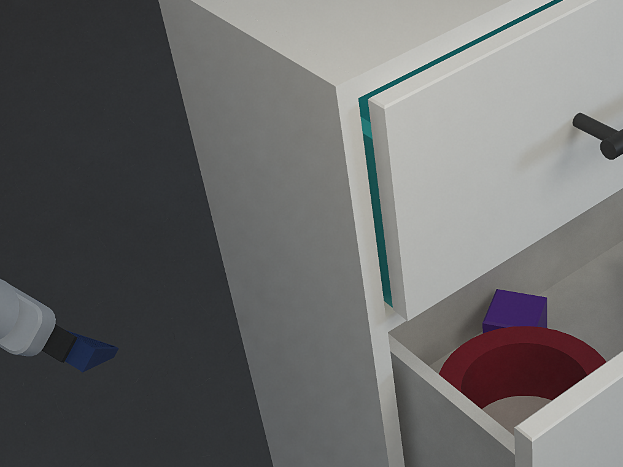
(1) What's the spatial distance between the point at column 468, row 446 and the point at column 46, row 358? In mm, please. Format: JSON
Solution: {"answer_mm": 775}
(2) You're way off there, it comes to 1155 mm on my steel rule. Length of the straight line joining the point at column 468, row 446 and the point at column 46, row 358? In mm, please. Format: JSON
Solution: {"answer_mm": 1155}
